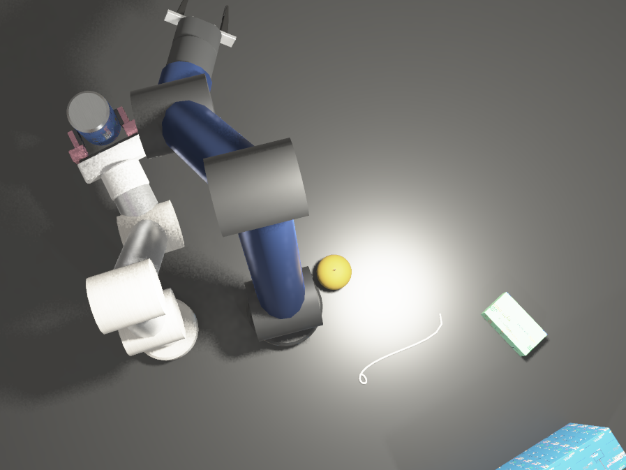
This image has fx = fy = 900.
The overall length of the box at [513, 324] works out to 0.3 feet.
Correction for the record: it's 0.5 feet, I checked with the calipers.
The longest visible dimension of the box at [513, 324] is 0.5 feet.
